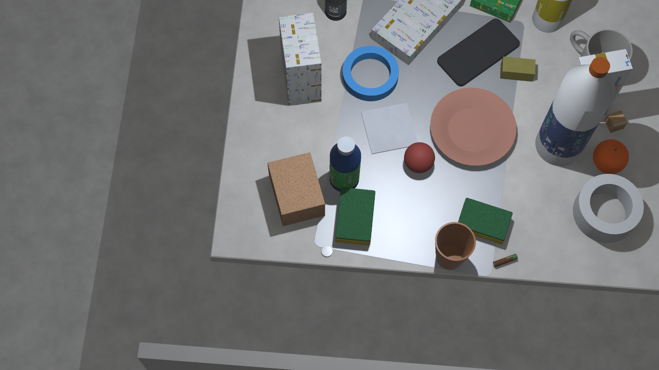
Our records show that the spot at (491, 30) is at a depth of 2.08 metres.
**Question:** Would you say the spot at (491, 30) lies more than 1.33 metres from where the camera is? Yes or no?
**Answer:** Yes.

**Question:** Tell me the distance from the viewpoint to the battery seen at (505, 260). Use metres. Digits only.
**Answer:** 1.9

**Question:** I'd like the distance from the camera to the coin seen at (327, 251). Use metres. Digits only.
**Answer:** 1.91

